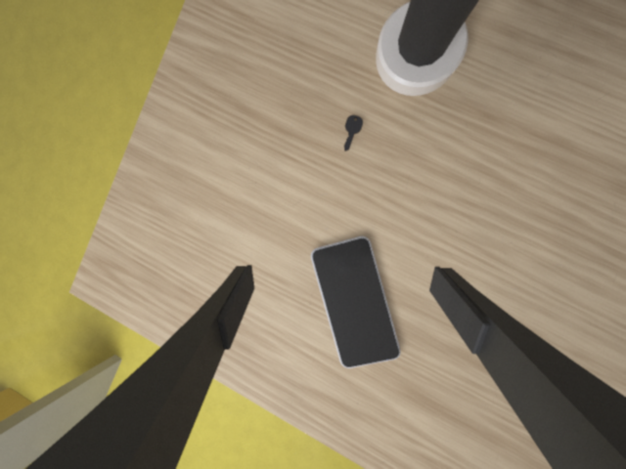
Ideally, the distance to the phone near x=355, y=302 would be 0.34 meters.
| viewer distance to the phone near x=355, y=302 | 0.278 meters |
